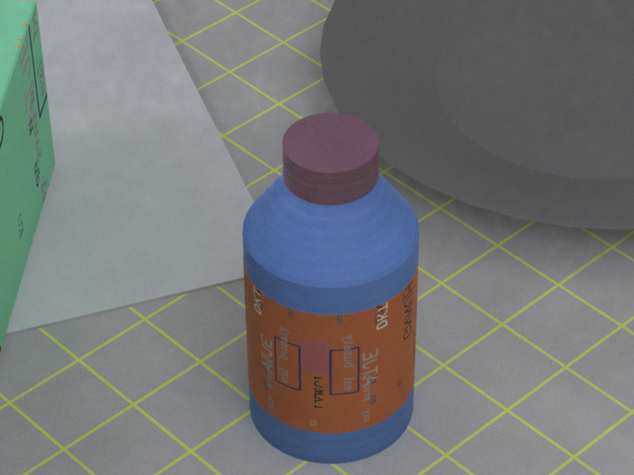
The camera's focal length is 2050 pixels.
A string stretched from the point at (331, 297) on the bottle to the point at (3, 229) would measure 0.144 m.
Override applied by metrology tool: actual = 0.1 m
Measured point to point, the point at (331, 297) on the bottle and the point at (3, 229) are 0.1 m apart.
